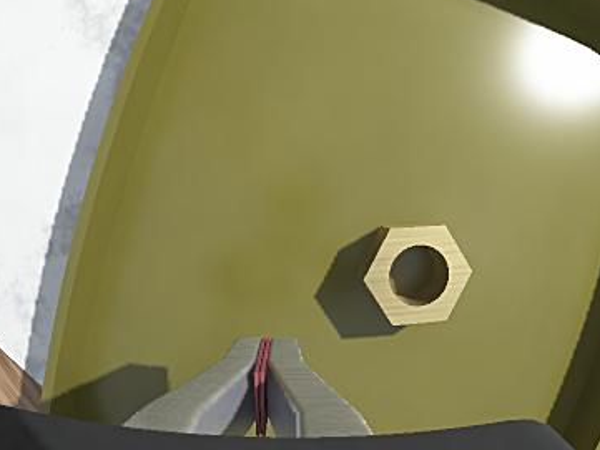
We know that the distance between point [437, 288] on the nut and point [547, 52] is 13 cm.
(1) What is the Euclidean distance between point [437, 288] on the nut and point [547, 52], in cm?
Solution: 13 cm.
